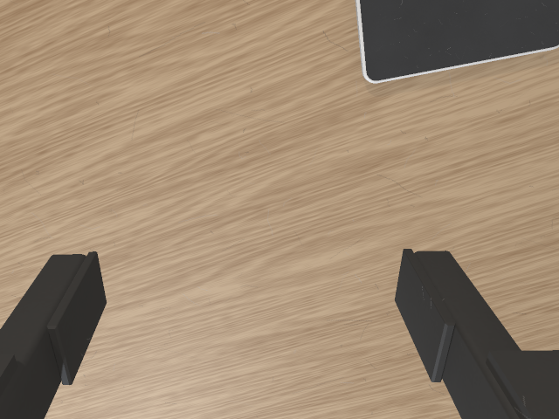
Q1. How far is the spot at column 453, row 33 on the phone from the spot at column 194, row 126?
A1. 20 cm.

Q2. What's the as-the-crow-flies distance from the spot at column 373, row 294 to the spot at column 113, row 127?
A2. 27.2 cm.

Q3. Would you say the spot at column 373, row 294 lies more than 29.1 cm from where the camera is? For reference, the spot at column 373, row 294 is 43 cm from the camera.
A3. Yep.

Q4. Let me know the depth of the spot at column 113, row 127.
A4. 36 cm.

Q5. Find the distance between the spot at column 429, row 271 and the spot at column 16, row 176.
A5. 36.8 cm.

